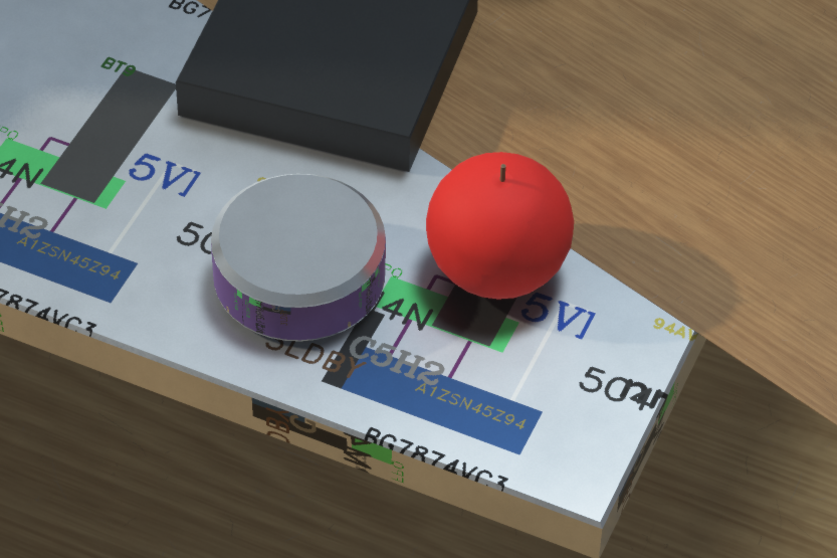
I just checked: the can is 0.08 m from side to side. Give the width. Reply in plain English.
That's given as 0.08 m.
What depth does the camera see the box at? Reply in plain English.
Depth: 1.36 m.
